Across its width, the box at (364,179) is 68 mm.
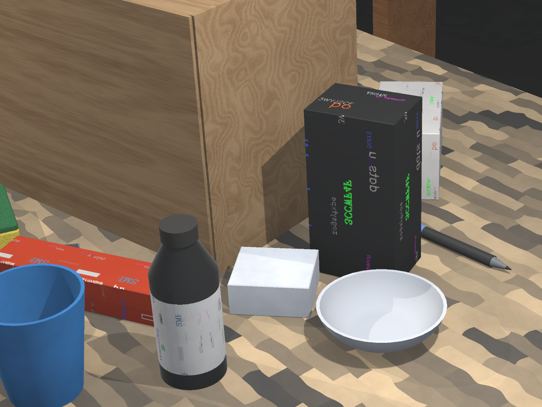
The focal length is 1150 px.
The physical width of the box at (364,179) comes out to 68 mm.
